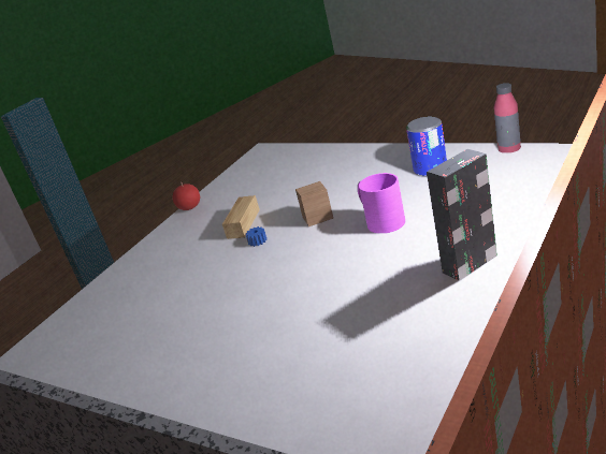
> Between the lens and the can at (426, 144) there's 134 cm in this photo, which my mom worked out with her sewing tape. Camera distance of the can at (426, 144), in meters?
1.34 m
